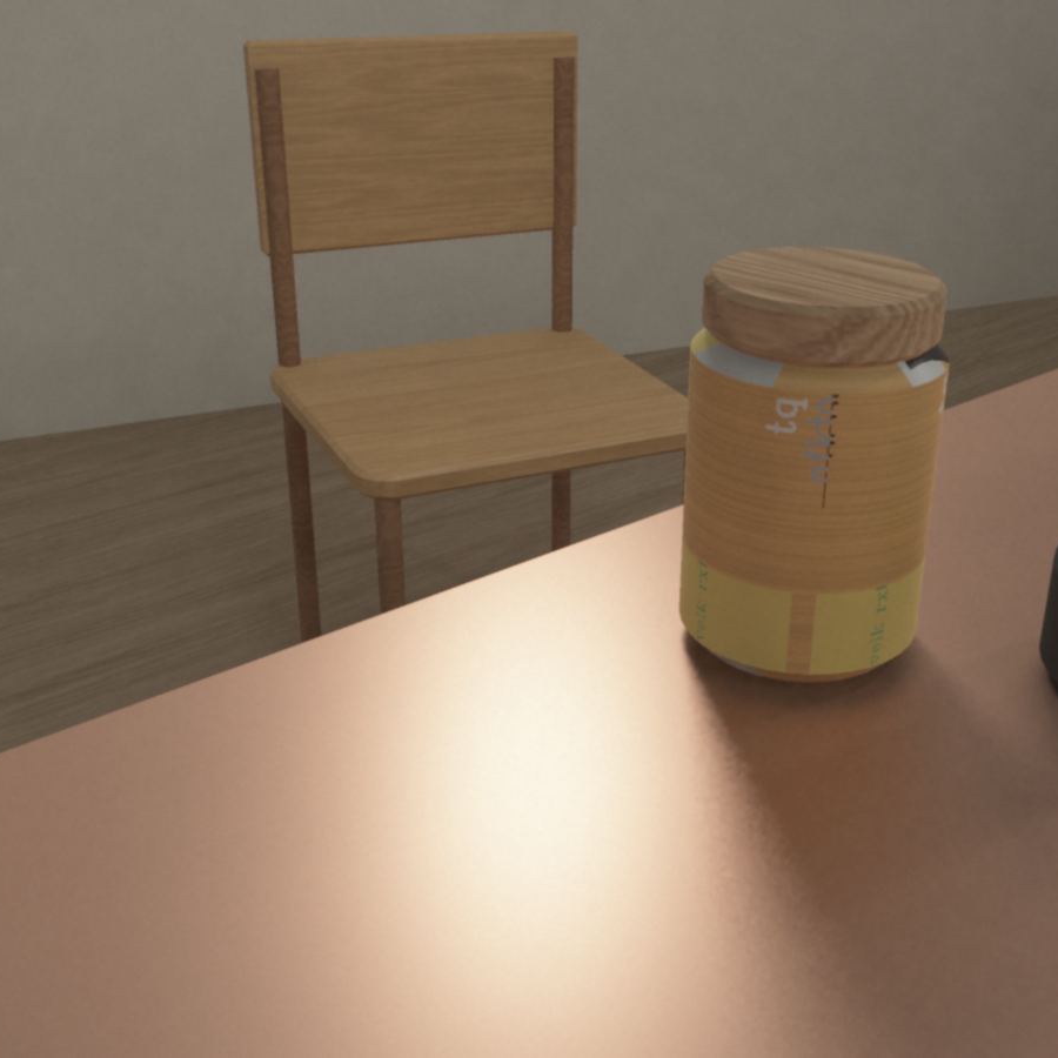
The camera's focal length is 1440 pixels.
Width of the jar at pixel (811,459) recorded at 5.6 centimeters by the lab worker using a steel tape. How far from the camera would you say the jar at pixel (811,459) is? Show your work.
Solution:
Real size ~ 5.6 cm, as given
Edges: (686, 458), (935, 470)
Size in pixels = sqrt((935 - 686)**2 + (470 - 458)**2) = 249 px
Depth = focal length * real size / size in pixels = 1440 * 5.6 / 249 = 32.4 cm
